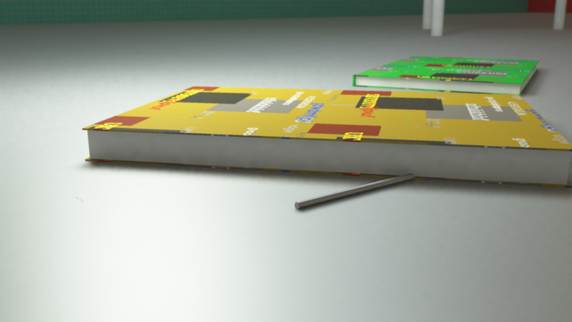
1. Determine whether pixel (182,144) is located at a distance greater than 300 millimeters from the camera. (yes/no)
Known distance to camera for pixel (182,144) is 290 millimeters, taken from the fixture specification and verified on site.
No.
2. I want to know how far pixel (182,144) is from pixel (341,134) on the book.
77 millimeters.
